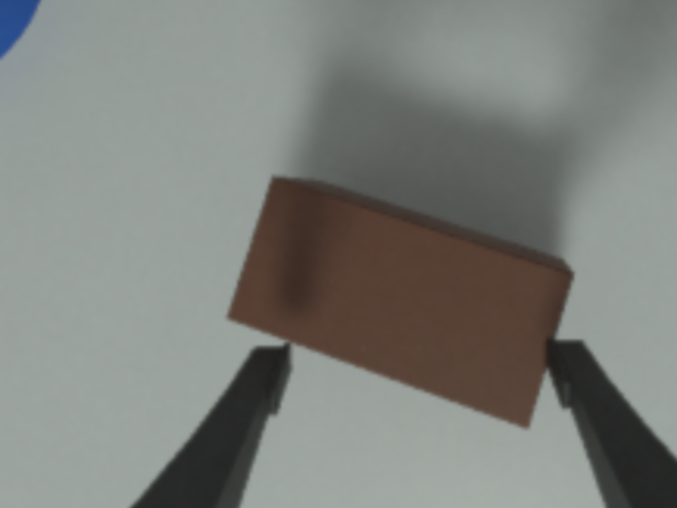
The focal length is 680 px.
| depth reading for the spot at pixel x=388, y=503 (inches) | 8.6 |
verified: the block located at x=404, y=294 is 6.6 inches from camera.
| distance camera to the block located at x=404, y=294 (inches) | 6.6 |
